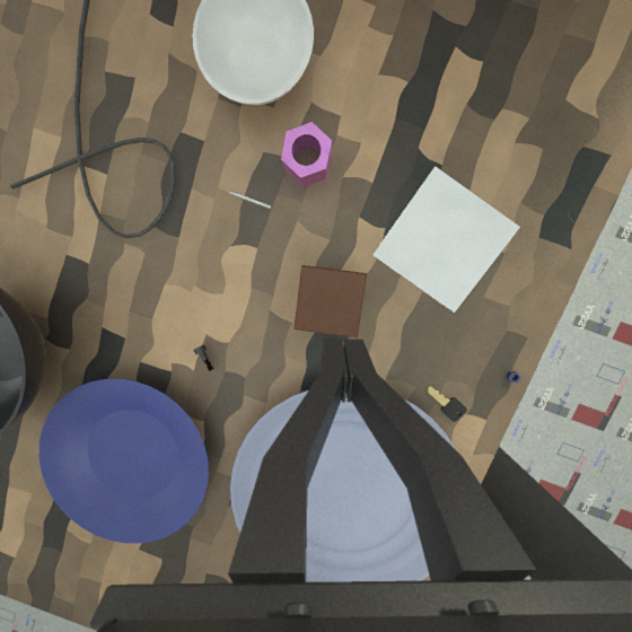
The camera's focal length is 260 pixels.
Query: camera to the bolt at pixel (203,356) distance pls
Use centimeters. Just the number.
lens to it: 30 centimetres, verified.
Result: 30
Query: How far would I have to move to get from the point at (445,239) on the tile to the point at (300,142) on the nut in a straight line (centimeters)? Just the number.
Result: 18.2
